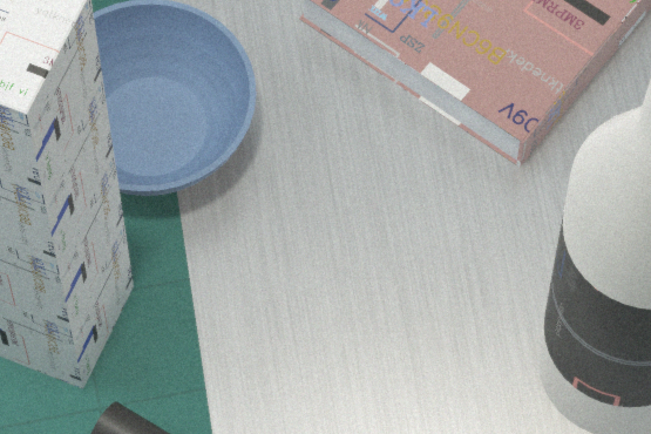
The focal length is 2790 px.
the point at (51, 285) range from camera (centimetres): 120
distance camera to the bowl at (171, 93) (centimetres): 136
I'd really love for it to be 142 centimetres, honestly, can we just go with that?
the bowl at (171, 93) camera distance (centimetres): 136
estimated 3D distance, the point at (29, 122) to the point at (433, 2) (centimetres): 35
